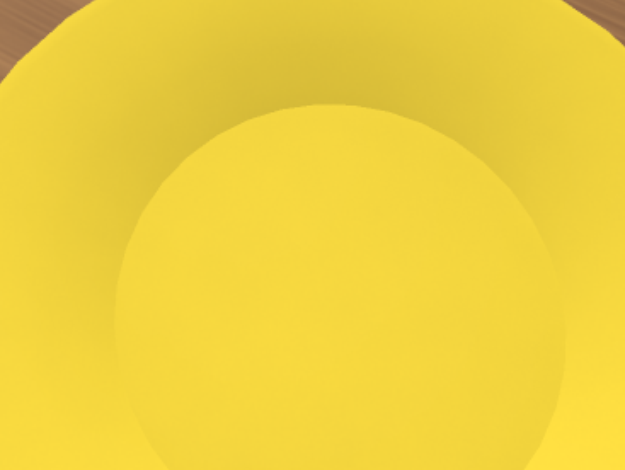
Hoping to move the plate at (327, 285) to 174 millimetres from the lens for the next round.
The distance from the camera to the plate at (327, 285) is 159 millimetres.
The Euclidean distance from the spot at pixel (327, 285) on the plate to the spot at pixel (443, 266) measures 24 millimetres.
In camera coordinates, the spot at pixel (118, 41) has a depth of 158 millimetres.
